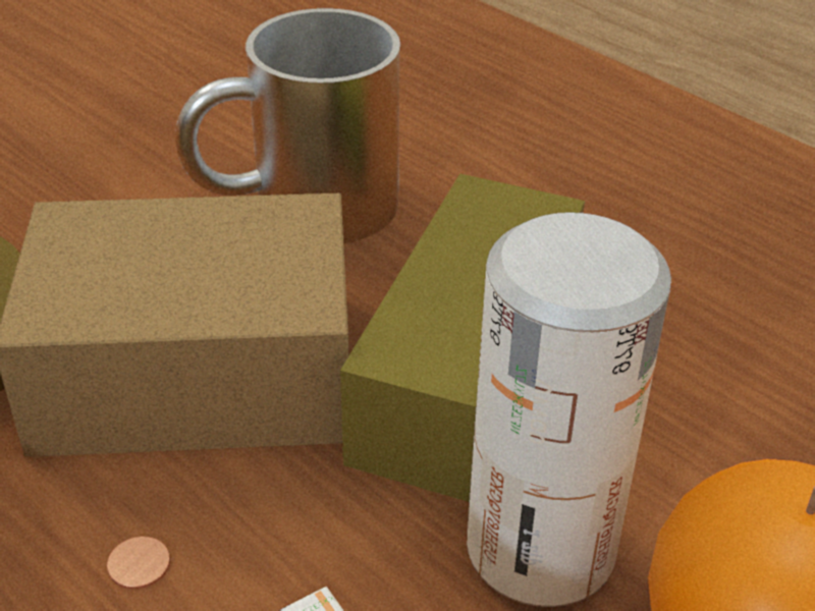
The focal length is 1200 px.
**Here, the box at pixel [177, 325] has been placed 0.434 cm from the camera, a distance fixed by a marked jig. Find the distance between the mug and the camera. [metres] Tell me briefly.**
I'd say 0.522 m.

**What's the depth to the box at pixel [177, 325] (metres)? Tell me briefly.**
I think there's been a mix-up: it looks like 0.434 m, not 0.434 cm.

